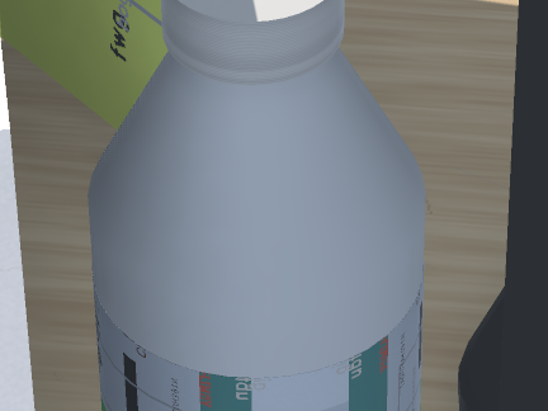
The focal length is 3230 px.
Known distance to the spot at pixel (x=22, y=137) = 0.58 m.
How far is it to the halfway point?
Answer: 0.29 m
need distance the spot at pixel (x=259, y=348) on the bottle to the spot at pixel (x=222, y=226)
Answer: 0.018 m
